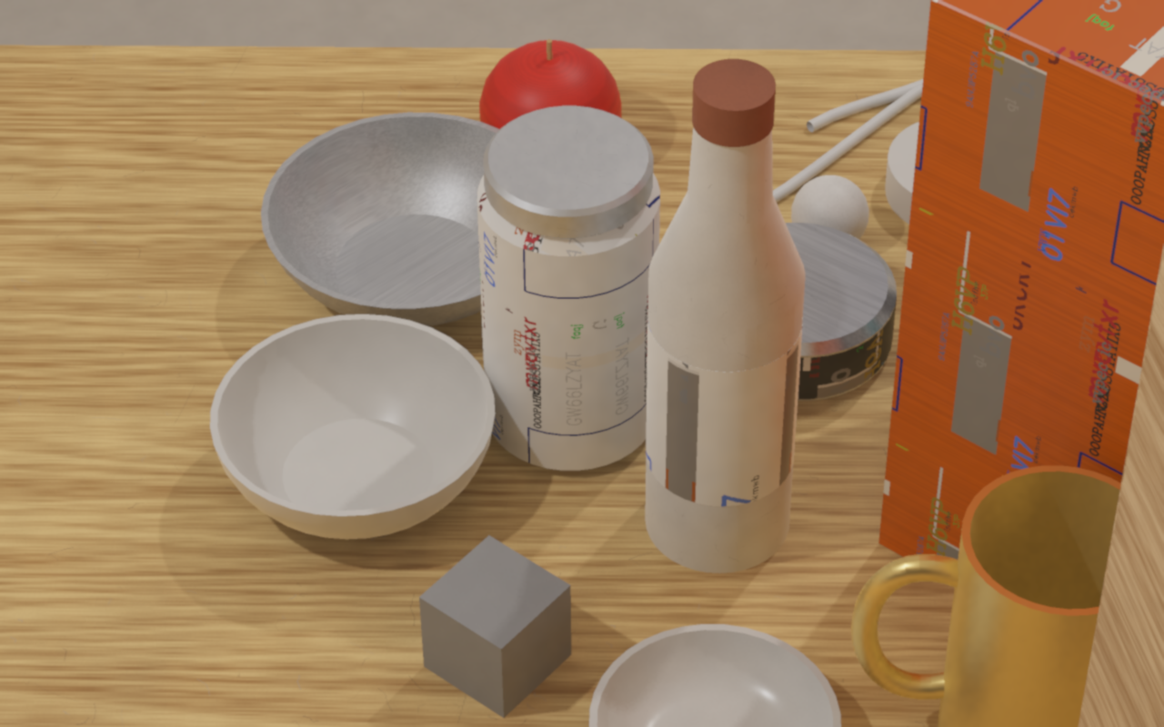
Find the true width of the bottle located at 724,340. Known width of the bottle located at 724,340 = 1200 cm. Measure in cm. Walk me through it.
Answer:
1200 cm can't be right, so I'll go by the picture.
Distance from the camera ≈ 112.8 cm
Opposite edges: (648, 311), (802, 320)
Apparent size = √((802 − 648)² + (320 − 311)²) = 154 px
Focal length ≈ 2950 px
Physical size = distance from the camera × apparent size ÷ focal length = 112.8 × 154 ÷ 2950 = 5.9 cm
